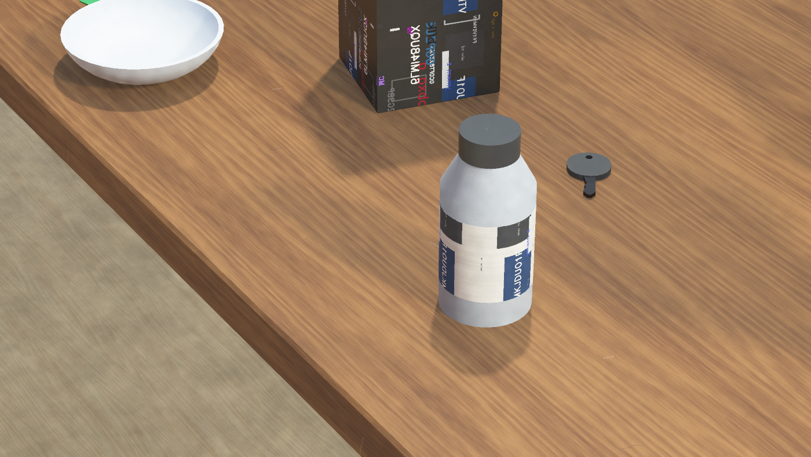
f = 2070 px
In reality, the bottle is 4.7cm wide.
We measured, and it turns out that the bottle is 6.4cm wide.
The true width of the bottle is 6.4cm.
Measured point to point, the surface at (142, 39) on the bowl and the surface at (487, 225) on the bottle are 49.4cm apart.
